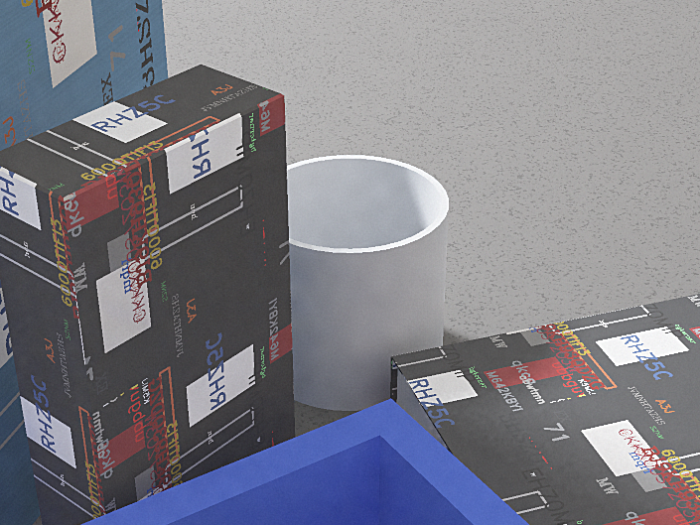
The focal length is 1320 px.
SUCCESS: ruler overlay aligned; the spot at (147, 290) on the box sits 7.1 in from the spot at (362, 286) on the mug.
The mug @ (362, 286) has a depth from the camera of 24.8 in.
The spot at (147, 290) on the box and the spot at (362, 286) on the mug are 7.1 in apart.
